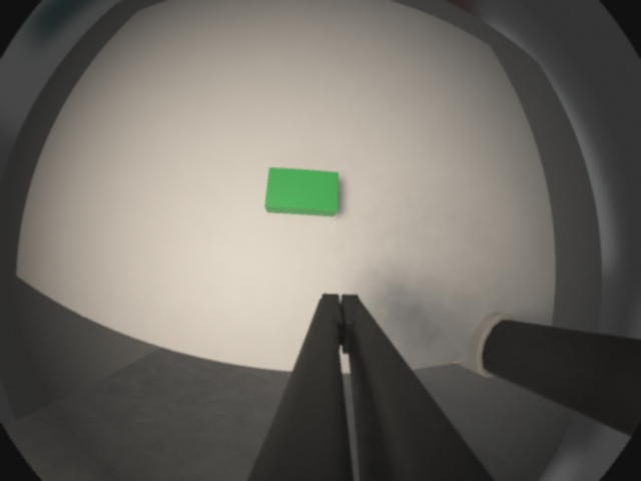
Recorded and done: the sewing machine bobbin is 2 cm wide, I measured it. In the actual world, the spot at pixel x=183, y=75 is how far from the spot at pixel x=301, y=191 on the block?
approx. 28.2 cm
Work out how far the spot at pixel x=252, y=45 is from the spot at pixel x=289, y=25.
approx. 9 cm
